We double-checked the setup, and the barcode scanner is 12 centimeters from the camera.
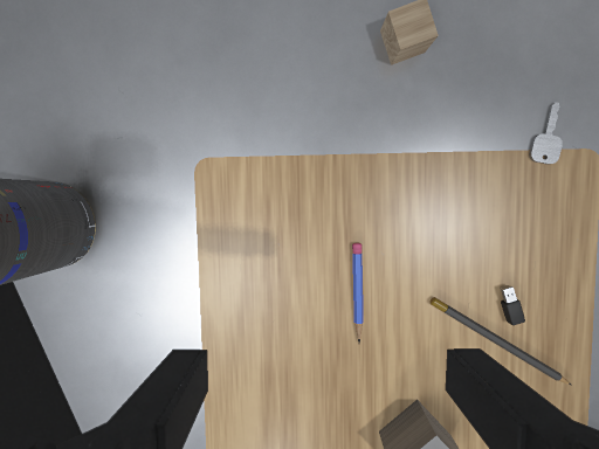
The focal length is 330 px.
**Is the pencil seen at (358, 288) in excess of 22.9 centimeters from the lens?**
yes

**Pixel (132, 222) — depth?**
28.8 centimeters

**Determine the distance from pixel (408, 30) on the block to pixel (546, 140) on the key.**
14.3 centimeters

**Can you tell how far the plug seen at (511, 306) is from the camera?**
27.4 centimeters

